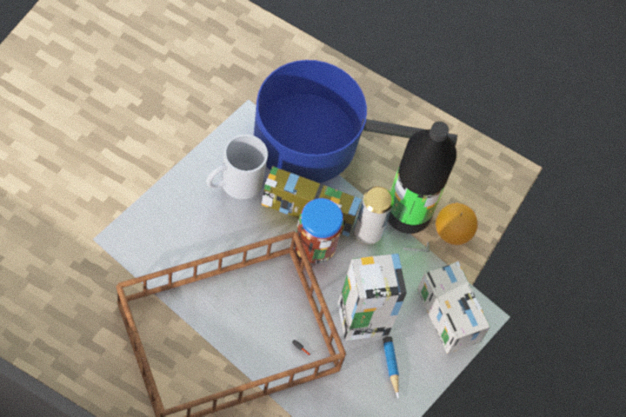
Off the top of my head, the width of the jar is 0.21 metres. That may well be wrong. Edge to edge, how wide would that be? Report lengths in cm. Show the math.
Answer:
Distance ≈ 241.8 cm
Opposite edges: (297, 225), (339, 236)
Span in pixels = √((339 - 297)² + (236 - 225)²) = 43 px
Focal length ≈ 1400 px
Real span = distance × span in pixels / focal length = 241.8 × 43 / 1400 = 7.4 cm
